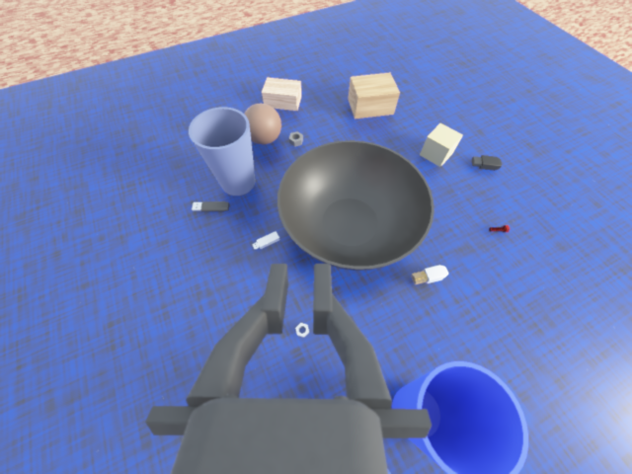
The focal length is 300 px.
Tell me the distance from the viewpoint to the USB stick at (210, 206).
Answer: 0.394m.
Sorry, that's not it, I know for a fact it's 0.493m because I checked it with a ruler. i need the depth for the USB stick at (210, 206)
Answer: 0.493m.
